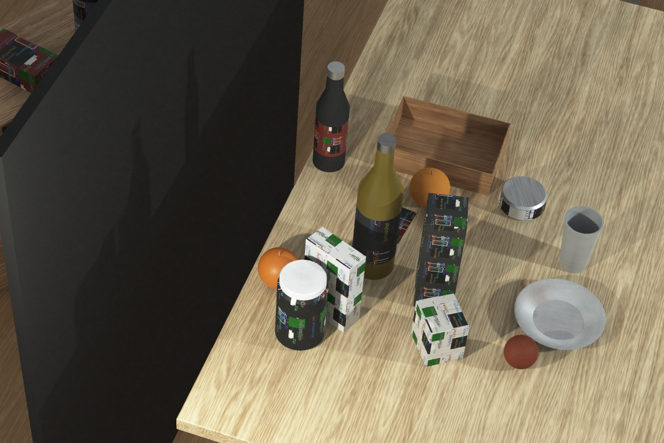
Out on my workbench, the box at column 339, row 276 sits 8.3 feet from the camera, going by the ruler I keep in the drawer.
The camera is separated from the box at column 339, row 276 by 8.3 feet.
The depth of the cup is 8.7 feet.
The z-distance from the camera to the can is 9.2 feet.
